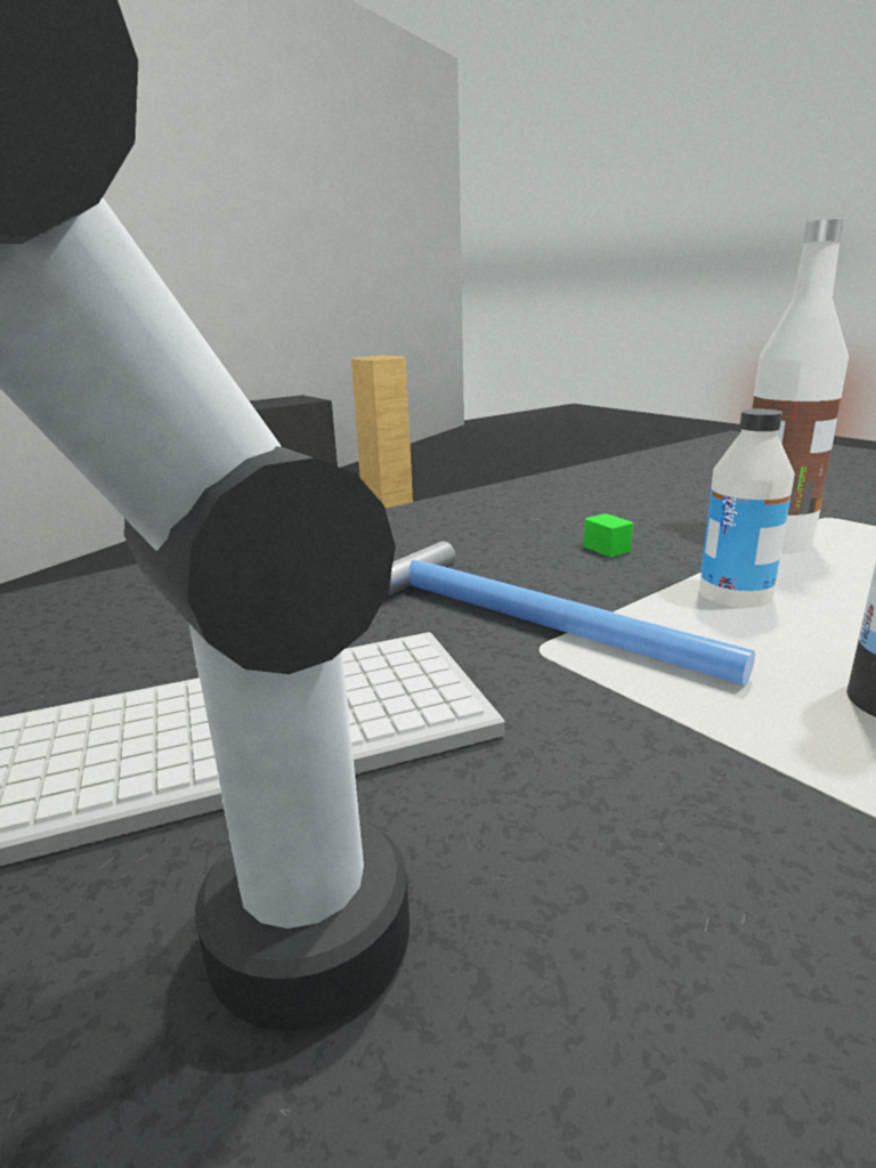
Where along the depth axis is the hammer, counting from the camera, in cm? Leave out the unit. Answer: 52.5
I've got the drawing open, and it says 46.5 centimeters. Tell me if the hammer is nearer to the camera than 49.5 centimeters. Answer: yep
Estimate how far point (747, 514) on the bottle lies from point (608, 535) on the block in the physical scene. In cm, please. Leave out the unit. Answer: 14.6
